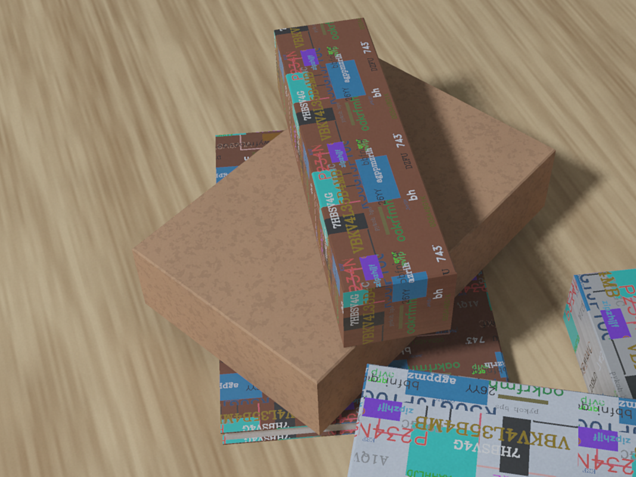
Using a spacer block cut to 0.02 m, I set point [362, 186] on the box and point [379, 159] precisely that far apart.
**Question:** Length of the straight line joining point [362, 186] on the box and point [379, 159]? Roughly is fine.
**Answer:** 0.02 m

